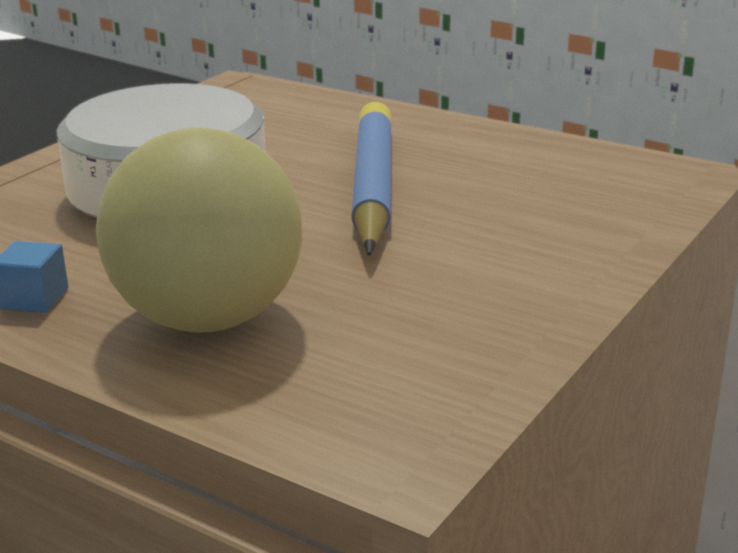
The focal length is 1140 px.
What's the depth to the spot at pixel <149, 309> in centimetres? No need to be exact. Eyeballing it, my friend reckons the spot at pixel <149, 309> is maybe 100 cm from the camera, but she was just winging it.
35 cm
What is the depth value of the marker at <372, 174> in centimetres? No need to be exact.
46 cm
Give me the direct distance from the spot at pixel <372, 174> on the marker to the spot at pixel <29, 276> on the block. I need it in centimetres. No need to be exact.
14 cm
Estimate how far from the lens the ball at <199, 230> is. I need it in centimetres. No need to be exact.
34 cm
